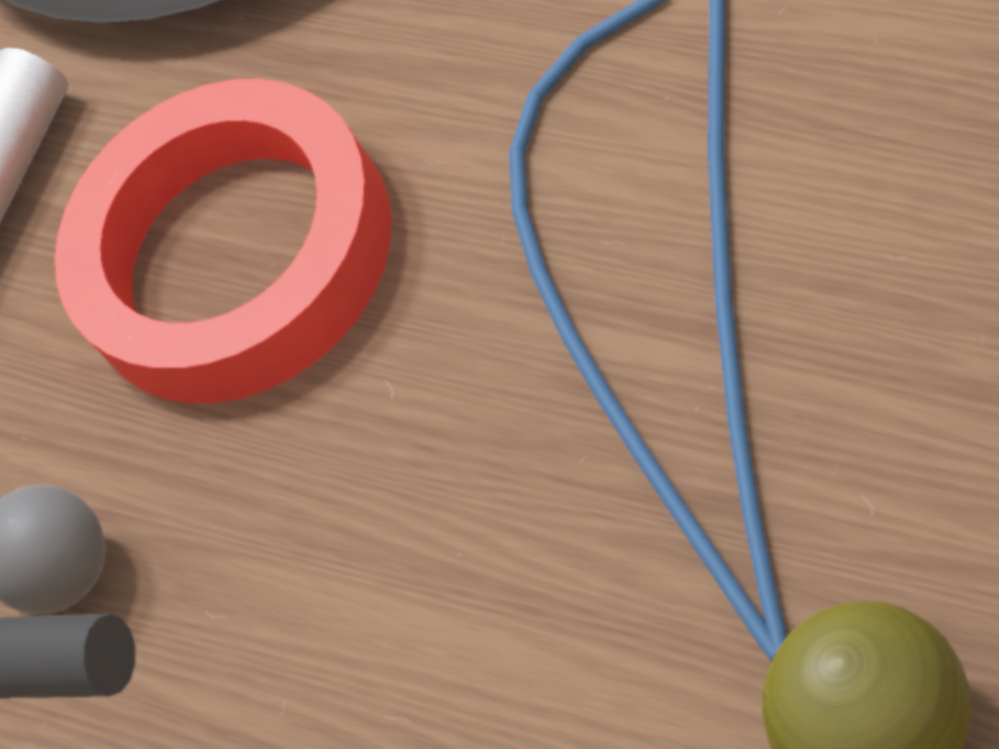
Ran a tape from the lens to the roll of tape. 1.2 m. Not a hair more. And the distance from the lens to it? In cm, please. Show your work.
Depth ~ 120.0 cm (from the question)
So the depth is 120.0 cm.
